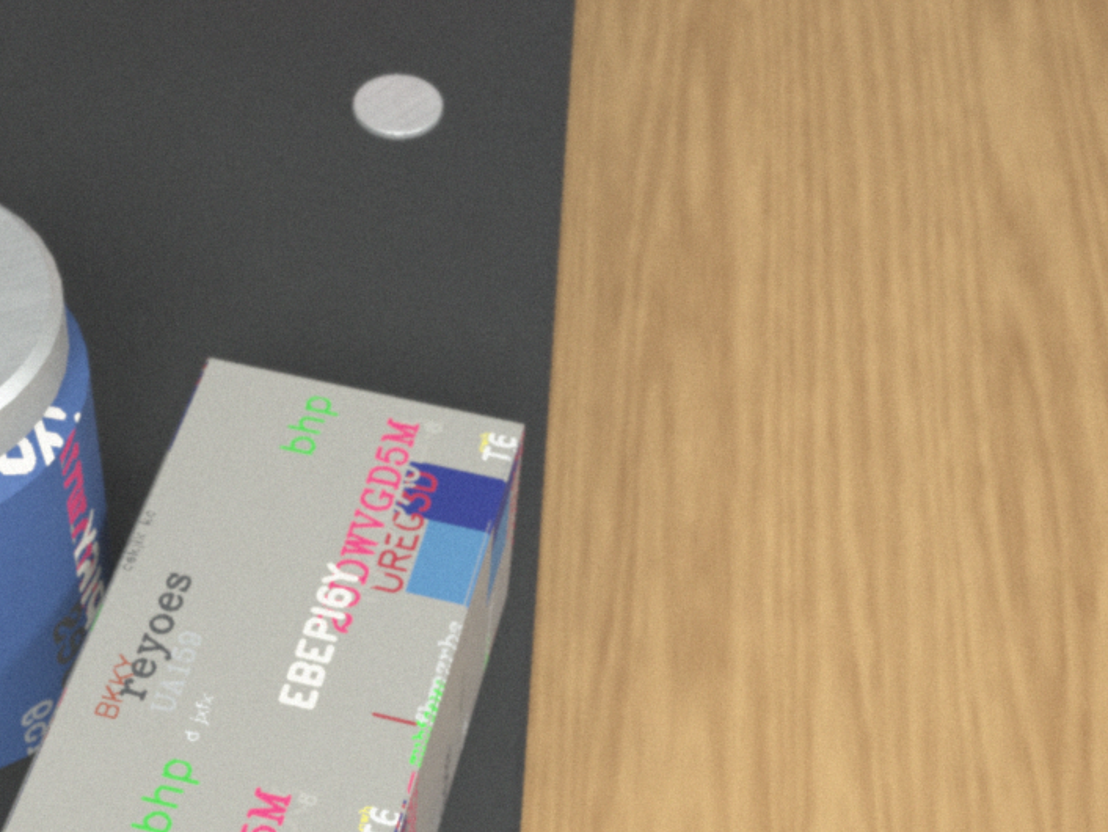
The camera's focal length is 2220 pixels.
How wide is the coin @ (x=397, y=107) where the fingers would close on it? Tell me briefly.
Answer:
0.9 inches
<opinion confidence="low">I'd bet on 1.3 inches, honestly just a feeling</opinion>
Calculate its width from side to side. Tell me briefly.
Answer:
I'd say 0.9 inches.
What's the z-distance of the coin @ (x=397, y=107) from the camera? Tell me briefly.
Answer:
It's roughly 22.2 inches from the lens.
